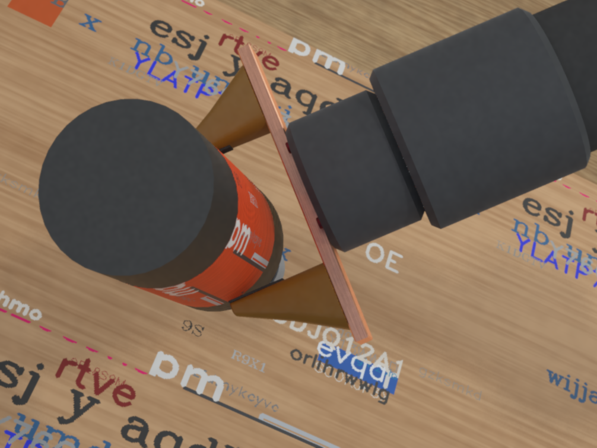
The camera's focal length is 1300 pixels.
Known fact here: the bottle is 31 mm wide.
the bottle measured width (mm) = 31
